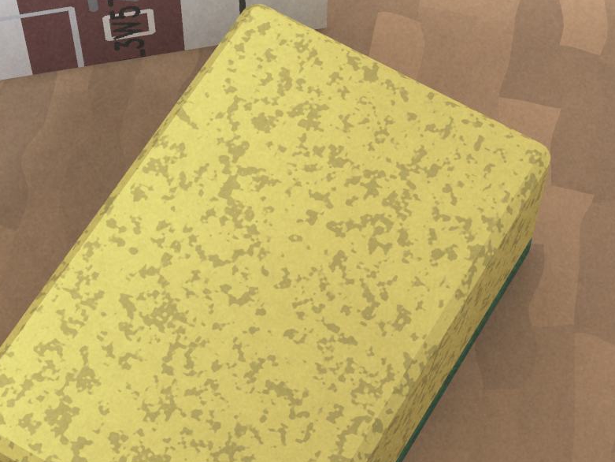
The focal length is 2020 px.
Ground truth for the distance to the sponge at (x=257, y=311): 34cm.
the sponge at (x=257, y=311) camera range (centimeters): 34
